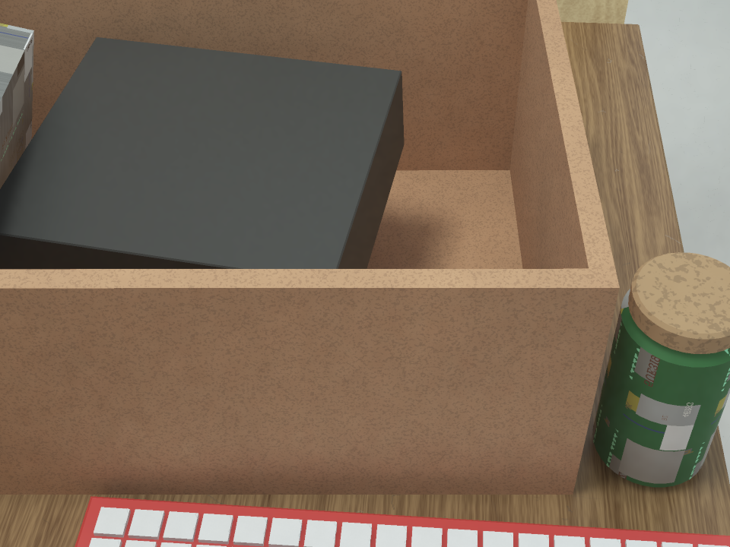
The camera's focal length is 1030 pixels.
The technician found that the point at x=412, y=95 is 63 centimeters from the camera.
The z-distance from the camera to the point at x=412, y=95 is 63 centimeters.
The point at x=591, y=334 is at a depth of 42 centimeters.
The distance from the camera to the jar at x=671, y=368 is 44 centimeters.
